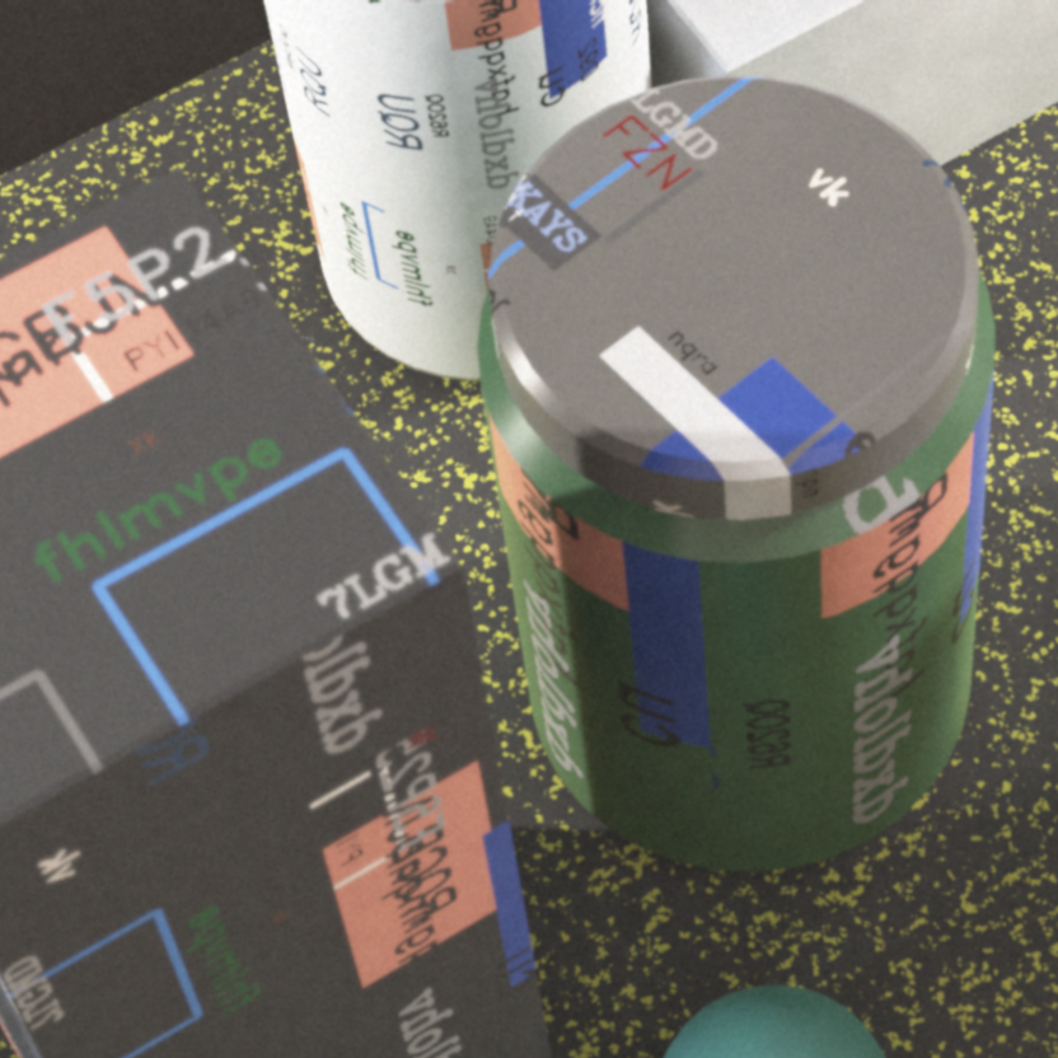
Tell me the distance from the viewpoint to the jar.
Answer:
About 505 millimeters.
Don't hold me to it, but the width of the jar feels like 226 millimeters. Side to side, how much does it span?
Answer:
About 77 millimeters.
